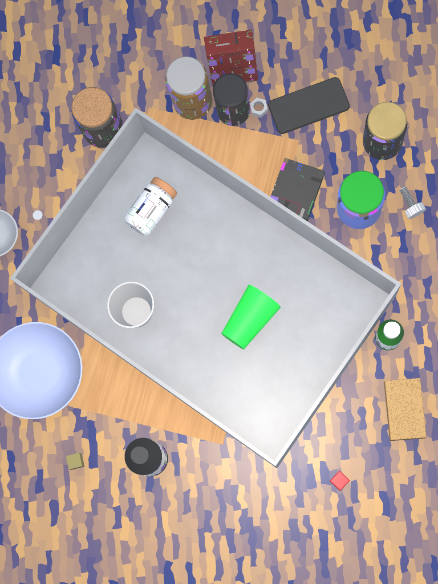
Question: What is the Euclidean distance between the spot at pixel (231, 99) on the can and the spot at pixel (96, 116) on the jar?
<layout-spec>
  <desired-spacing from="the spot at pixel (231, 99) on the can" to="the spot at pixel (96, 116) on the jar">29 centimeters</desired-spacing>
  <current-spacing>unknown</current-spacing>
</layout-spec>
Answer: Close to 26 centimeters.

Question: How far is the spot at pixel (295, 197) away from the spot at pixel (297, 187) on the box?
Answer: Around 2 centimeters, point to point.

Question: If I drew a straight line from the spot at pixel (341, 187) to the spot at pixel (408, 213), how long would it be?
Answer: Around 16 centimeters, point to point.

